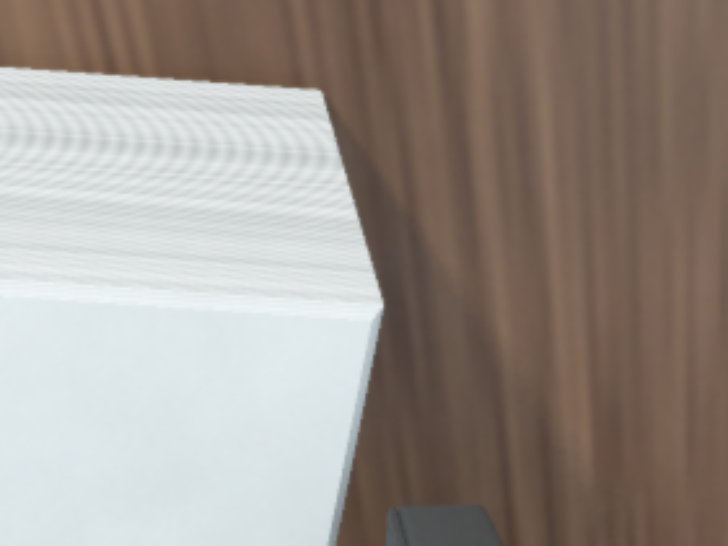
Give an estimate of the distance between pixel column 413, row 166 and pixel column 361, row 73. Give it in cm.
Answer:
Around 1.6cm, point to point.
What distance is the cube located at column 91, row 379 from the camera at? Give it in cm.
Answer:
About 12cm from the camera.
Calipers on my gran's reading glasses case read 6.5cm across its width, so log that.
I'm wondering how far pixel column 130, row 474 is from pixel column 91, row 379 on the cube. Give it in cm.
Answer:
They're about 1.2cm apart.
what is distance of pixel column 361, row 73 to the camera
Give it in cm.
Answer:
It's about 16.6cm away.
